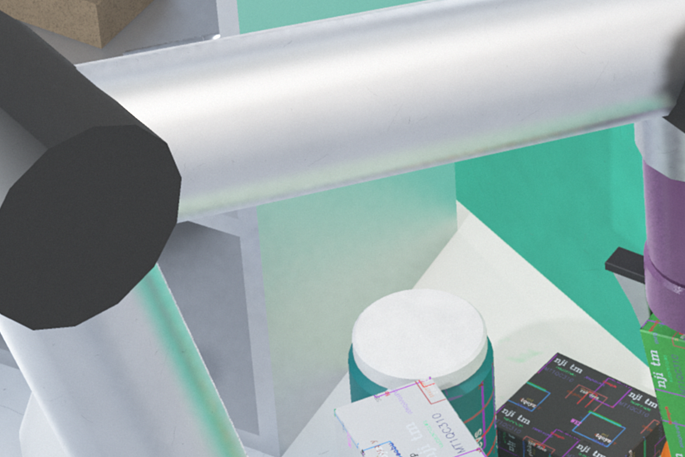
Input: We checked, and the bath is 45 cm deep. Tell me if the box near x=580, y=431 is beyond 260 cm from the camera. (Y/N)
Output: N
